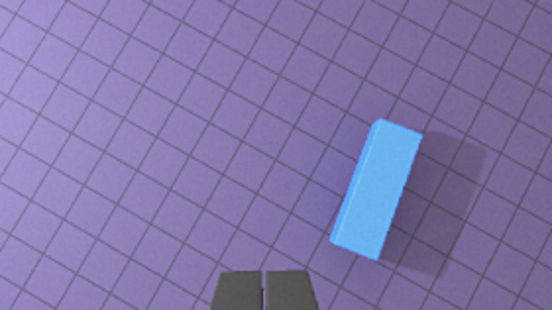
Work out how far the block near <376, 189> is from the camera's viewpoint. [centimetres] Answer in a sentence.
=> Seen from the camera, the block near <376, 189> lies at a depth of 41.4 centimeters.
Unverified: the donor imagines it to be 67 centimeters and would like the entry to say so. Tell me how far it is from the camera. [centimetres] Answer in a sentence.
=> Relative to the camera, the block near <376, 189> sits at a depth of 41.4 centimeters.
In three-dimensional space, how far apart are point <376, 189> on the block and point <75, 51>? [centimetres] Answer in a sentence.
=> Going straight from point <376, 189> on the block to point <75, 51> covers 25.6 centimeters.
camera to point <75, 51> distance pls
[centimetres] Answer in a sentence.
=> The camera is separated from point <75, 51> by 45.8 centimeters.
